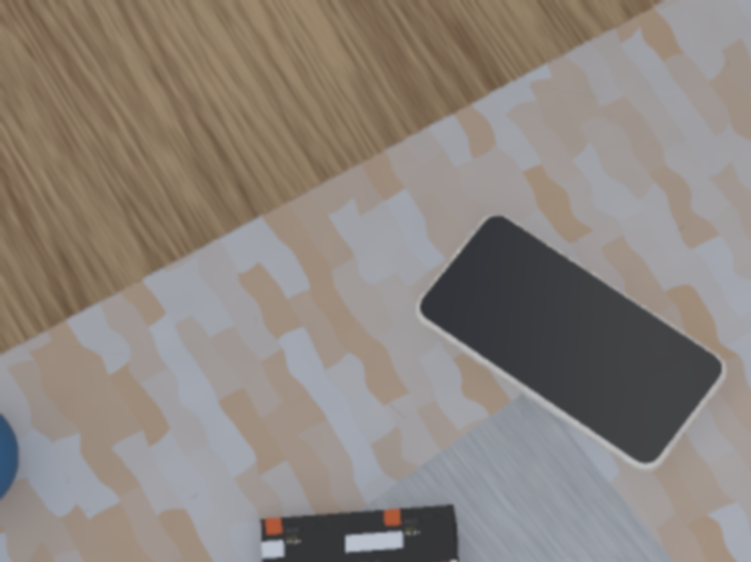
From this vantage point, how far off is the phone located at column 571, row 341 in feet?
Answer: I'd say 4.1 feet.
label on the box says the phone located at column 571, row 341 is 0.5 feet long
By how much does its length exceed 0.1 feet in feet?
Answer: That comes to 0.4 feet.
